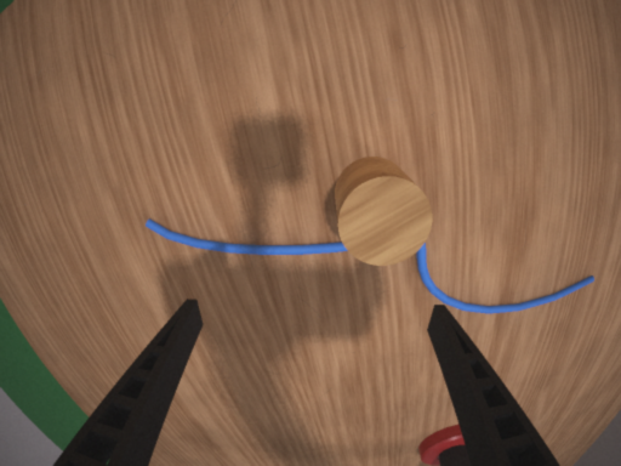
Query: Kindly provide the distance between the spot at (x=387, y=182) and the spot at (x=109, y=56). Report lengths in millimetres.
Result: 203 mm
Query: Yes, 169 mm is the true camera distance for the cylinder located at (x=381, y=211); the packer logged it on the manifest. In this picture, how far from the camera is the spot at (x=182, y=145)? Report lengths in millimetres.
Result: 211 mm
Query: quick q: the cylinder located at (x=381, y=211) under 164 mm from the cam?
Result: nope
